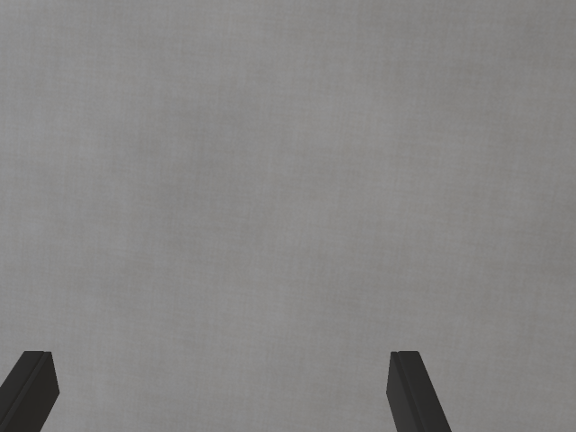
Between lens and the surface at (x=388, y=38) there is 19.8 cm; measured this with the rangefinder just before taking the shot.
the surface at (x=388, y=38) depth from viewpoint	19.8 cm.
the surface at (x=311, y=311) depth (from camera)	21.8 cm.
